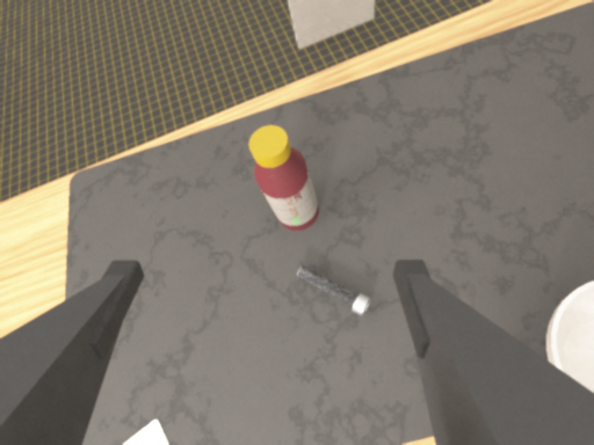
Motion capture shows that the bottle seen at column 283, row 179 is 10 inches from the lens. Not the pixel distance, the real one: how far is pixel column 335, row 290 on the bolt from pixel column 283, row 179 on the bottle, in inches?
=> 4.1 inches.
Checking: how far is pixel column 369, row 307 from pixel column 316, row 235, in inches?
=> 3.2 inches.
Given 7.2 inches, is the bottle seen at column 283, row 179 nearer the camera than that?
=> No.
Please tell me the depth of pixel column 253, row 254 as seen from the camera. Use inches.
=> 13.1 inches.
